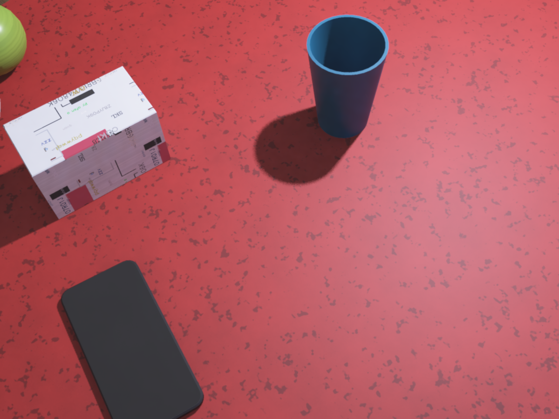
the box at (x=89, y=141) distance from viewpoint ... 62.6cm
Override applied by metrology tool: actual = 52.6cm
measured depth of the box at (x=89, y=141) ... 52.6cm
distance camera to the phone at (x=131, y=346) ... 50.1cm
